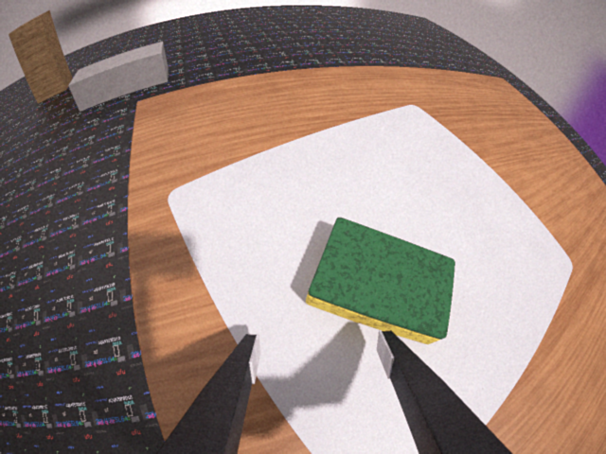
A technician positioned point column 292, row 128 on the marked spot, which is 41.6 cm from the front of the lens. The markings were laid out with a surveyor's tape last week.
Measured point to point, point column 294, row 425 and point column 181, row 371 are 11.4 cm apart.
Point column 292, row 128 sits 41.6 cm from the camera.
